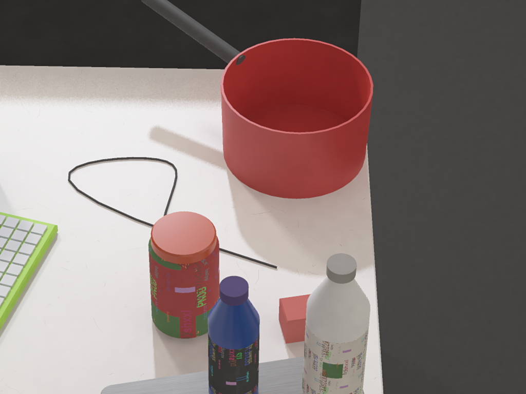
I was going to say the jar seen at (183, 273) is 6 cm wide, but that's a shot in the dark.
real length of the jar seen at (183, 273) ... 16 cm
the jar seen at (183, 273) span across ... 8 cm
